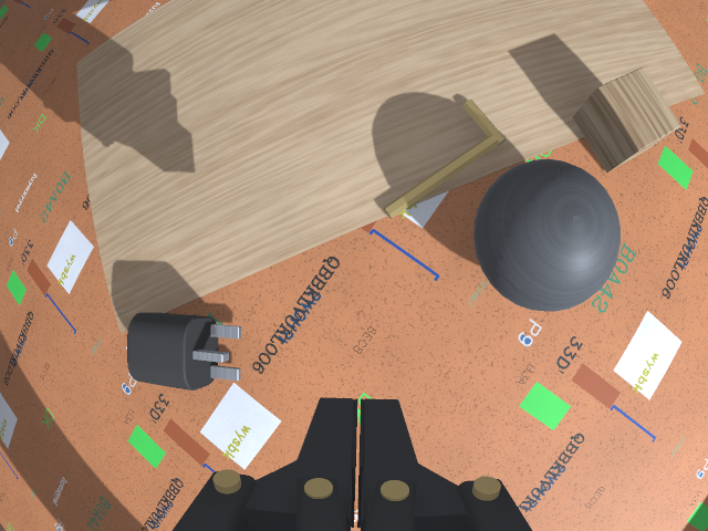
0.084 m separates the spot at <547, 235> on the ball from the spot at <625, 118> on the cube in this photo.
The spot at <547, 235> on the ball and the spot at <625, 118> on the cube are 0.084 m apart.
